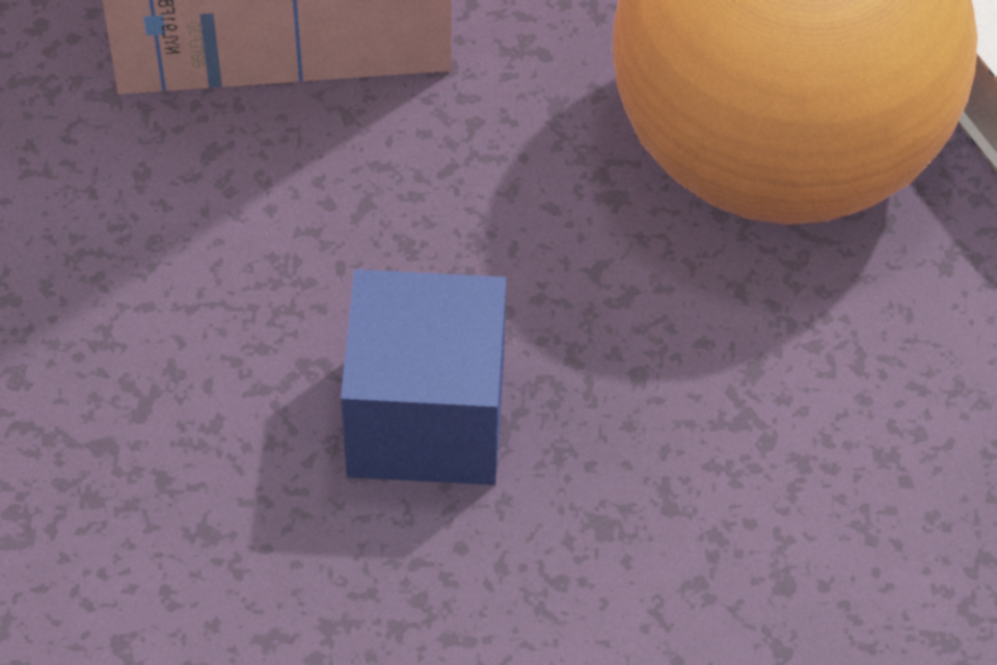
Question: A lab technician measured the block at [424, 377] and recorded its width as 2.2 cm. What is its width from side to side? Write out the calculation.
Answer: Real span ≈ 2.2 cm (from the question)
So the width is 2.2 cm.
